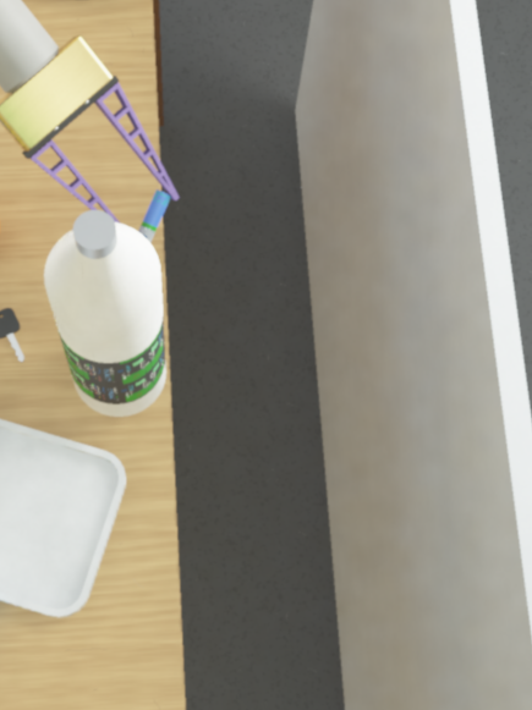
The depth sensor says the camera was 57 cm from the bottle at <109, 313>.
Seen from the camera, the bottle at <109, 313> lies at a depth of 57 cm.
